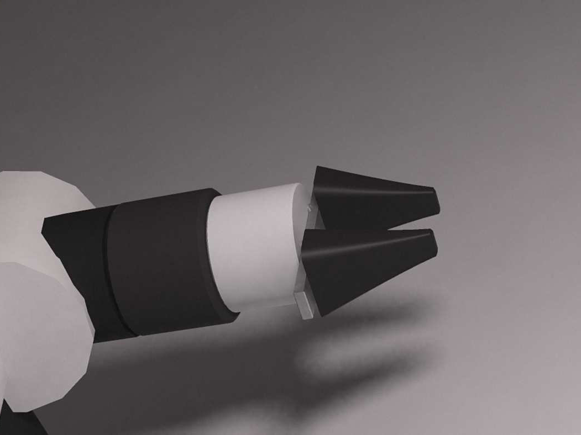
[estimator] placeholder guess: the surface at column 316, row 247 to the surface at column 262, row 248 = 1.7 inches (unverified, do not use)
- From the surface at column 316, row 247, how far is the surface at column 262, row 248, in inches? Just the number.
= 1.3
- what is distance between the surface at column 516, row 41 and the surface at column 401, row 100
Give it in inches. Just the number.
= 4.3
